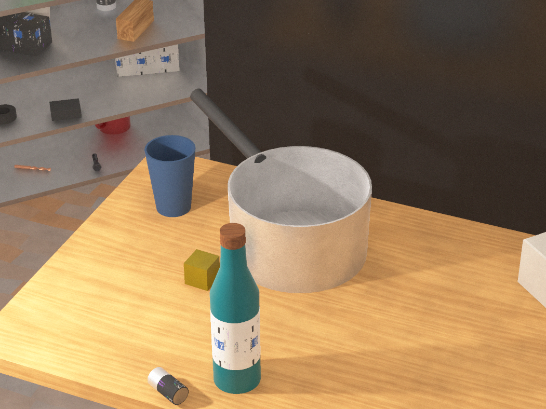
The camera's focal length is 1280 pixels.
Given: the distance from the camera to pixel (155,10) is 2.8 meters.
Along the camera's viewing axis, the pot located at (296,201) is 1.71 meters out.
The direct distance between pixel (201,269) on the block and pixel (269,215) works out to 0.18 meters.
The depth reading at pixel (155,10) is 2.8 meters.
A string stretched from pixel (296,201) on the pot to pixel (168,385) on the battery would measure 0.39 meters.
